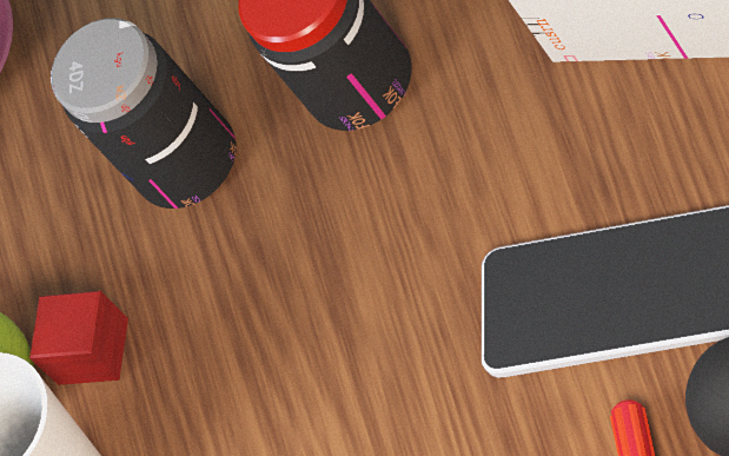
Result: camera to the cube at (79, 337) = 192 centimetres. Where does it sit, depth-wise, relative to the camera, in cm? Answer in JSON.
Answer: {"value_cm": 192}
